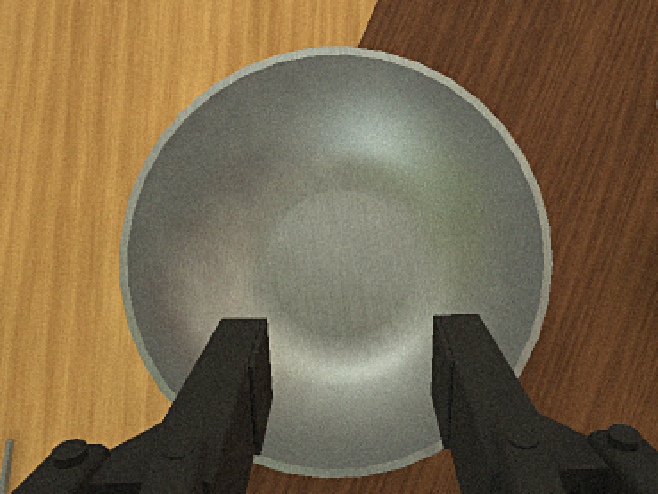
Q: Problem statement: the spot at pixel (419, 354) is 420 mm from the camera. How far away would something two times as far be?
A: 840 mm
